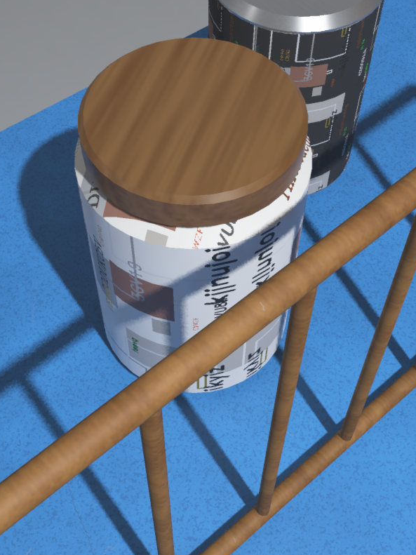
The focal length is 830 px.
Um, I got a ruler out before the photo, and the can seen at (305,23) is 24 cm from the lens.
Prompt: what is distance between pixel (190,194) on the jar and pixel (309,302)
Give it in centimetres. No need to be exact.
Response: 5 cm

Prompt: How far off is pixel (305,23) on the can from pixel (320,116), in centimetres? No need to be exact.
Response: 4 cm

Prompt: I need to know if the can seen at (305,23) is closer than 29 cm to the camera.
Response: yes

